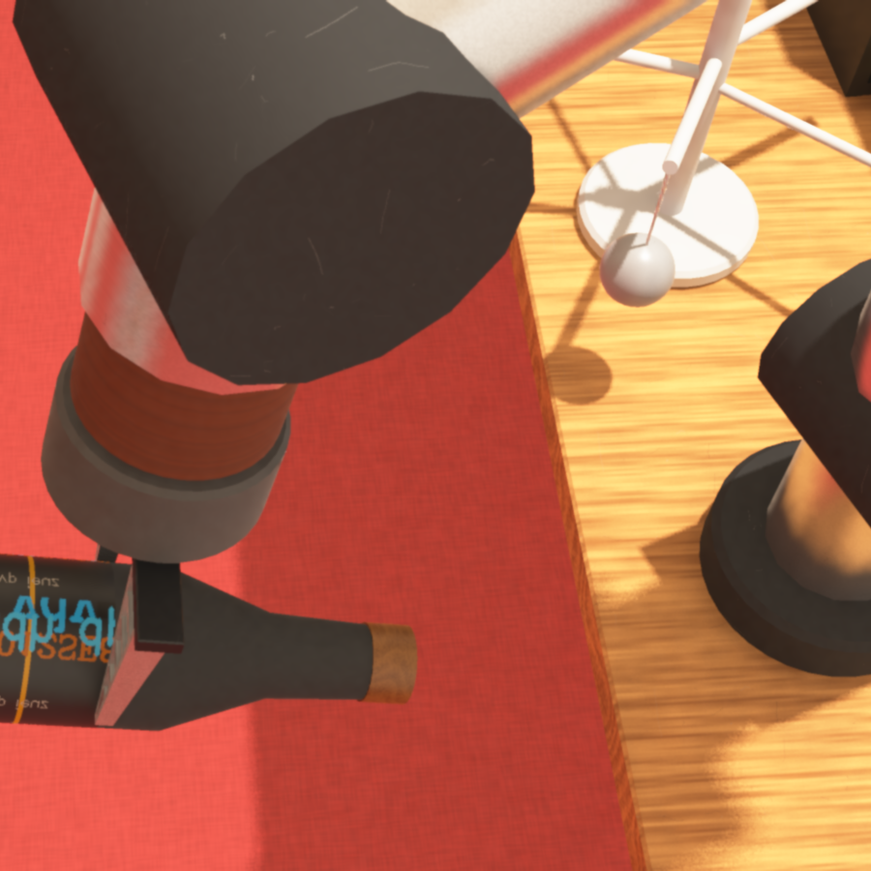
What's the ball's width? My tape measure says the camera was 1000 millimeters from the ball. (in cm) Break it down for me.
Distance from the camera ≈ 100.0 cm (given)
Endpoints: (599, 270), (675, 270)
Span in pixels = 675 - 599 = 76 px
Focal length ≈ 1720 px
Actual span = distance from the camera × span in pixels / focal length = 100.0 × 76 / 1720 = 4.4 cm
